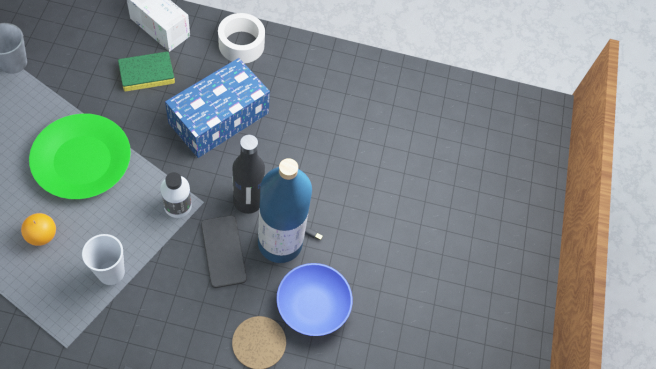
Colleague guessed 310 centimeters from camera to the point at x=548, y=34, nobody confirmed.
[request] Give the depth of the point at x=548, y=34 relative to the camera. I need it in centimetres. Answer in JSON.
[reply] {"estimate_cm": 261}
